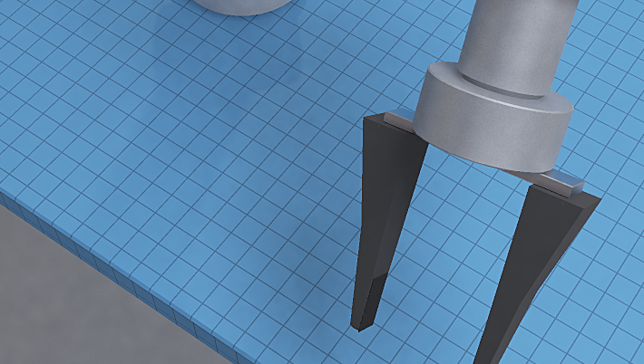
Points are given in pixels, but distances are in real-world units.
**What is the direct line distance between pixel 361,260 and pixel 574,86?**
29.9 cm

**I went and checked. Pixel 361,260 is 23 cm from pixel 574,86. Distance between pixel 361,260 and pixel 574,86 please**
23 cm

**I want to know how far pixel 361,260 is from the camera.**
40.4 cm

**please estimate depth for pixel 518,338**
49.6 cm

